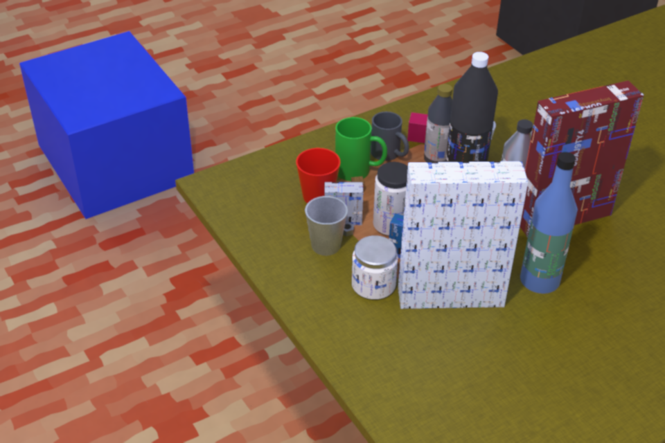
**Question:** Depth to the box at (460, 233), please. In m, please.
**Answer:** About 1.73m

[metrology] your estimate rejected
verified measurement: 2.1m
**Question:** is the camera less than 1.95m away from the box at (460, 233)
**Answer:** Nope

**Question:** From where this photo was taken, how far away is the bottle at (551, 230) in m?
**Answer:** About 2.16m

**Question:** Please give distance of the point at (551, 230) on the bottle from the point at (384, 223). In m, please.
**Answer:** About 0.42m

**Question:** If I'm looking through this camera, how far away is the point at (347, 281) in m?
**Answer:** About 2.32m

